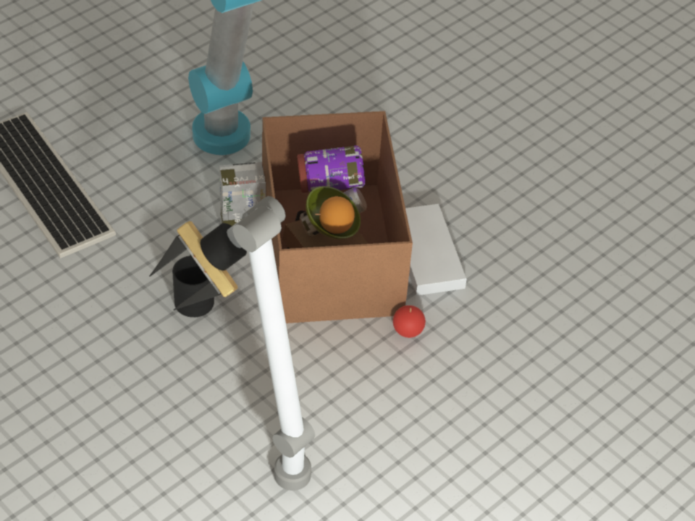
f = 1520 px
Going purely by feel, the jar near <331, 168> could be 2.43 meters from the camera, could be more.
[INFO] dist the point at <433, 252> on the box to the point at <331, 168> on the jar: 0.29 meters
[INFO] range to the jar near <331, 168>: 3.11 meters
